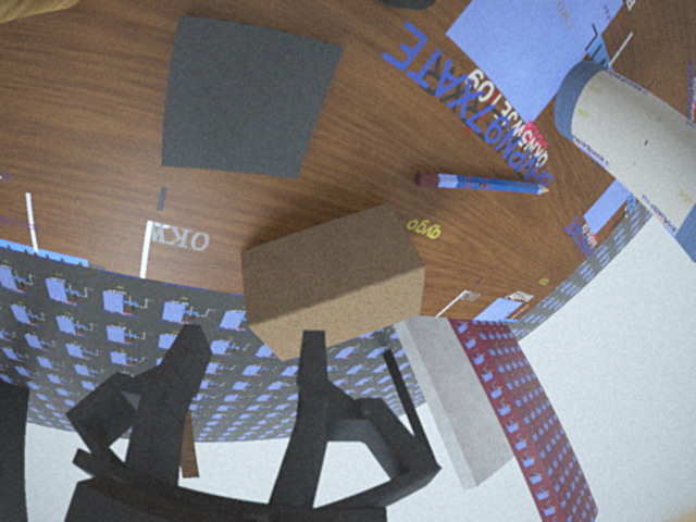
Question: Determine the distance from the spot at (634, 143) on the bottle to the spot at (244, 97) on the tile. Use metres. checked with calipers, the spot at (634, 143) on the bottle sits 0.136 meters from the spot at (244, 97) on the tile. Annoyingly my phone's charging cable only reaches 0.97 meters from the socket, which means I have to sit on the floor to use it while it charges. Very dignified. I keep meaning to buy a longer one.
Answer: 0.136

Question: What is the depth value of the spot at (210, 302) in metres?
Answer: 0.985

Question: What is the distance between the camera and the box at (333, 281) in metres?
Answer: 0.102

